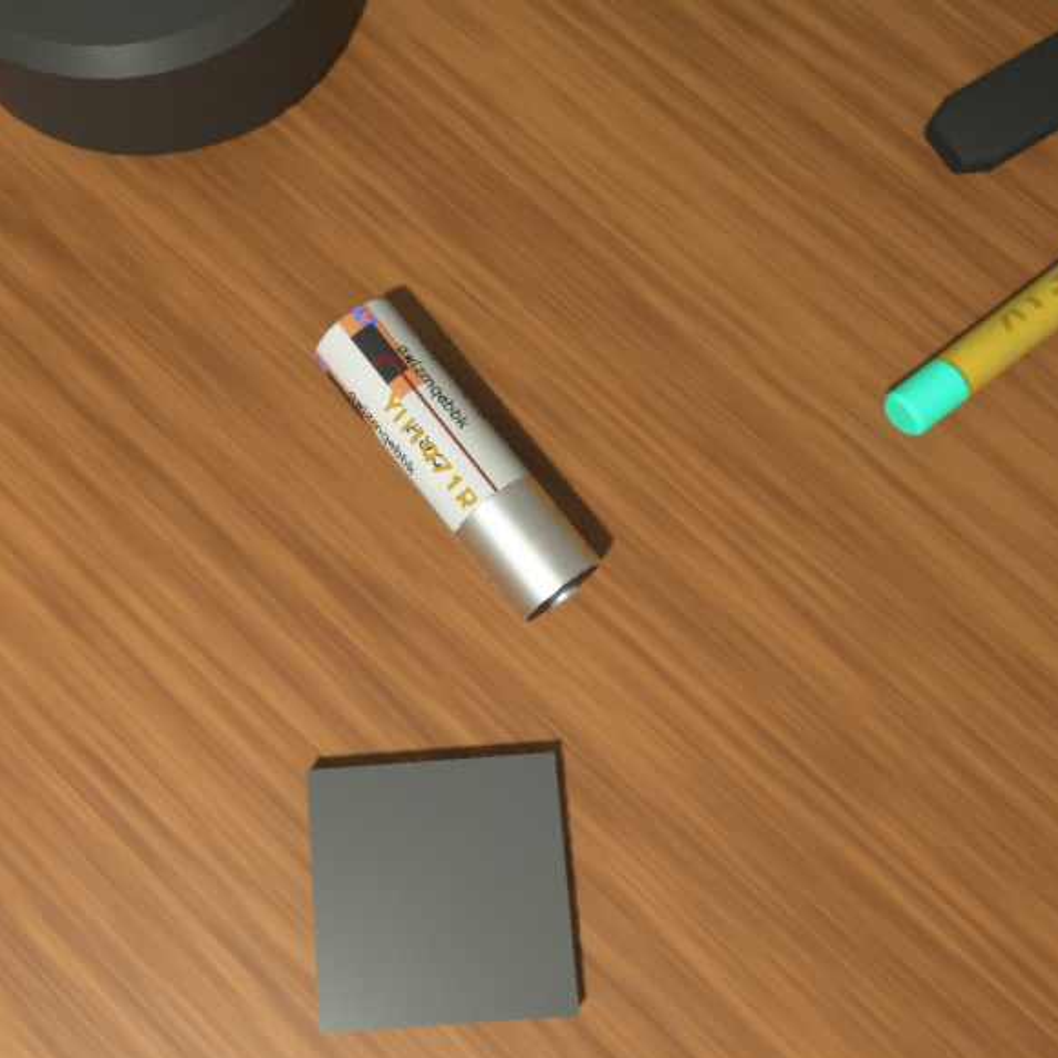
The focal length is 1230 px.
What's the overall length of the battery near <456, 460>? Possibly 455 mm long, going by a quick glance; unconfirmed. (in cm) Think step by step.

Depth ≈ 22.6 cm
Edges: (340, 319), (568, 599)
Size in pixels = √((568 − 340)² + (599 − 319)²) = 361 px
Real size = depth × size in pixels ÷ focal length = 22.6 × 361 ÷ 1230 = 6.6 cm
